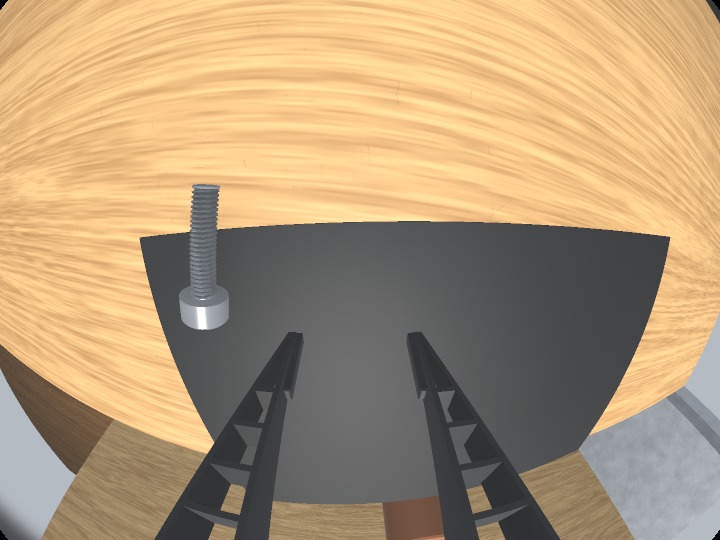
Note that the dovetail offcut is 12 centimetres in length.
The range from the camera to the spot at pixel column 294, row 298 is 12.1 centimetres.
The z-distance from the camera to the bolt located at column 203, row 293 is 10.2 centimetres.
